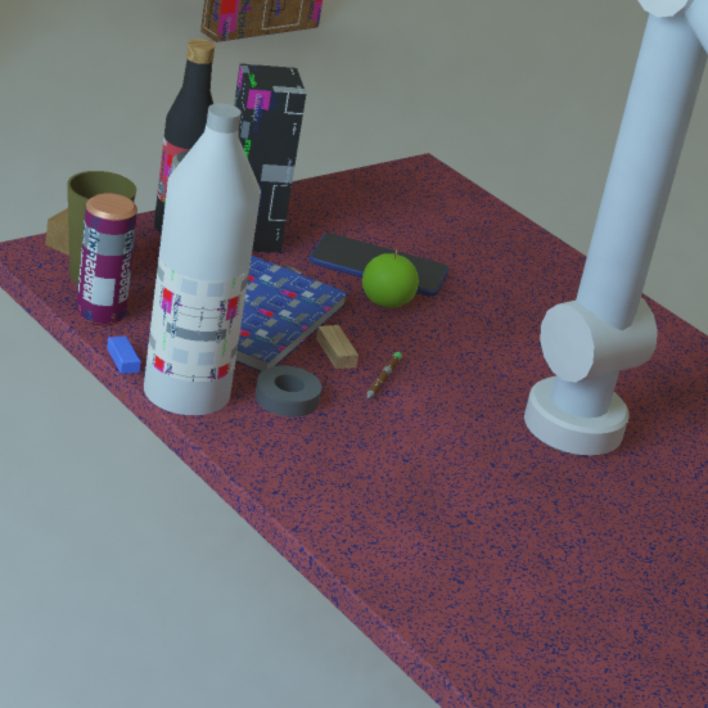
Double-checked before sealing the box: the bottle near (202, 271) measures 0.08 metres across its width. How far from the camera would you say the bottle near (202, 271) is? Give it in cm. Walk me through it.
Physical span = 8.0 cm (as stated)
Endpoints: (160, 252), (248, 265)
Apparent span = sqrt((248 - 160)^2 + (265 - 252)^2) = 89 px
Focal length: about 1730 px
Distance = focal length * physical span / apparent span = 1730 * 8.0 / 89 = 155.5 cm
